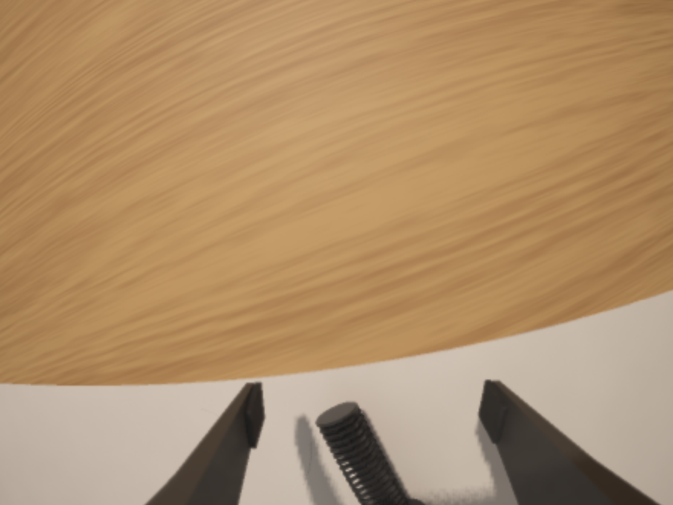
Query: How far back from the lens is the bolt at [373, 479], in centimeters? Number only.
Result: 11.1
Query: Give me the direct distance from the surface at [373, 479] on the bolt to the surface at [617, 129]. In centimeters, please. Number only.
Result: 16.2
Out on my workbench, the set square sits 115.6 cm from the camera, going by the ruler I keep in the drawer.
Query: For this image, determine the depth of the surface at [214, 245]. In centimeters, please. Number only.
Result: 13.8
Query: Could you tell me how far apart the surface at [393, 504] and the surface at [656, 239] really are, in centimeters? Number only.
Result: 14.5
